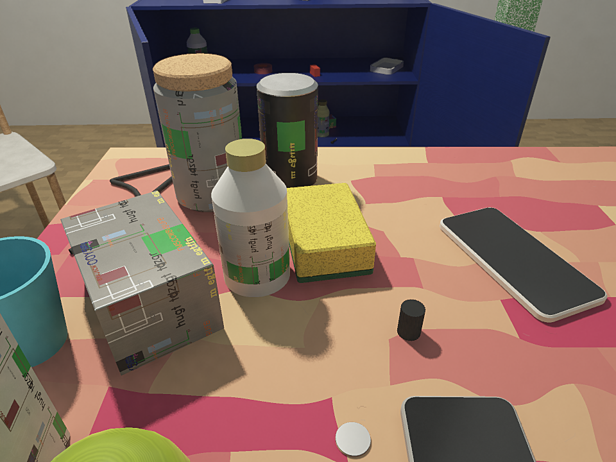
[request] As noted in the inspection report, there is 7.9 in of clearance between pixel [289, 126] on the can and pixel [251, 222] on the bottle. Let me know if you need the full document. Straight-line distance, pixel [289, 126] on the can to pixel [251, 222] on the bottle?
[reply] 7.9 in.
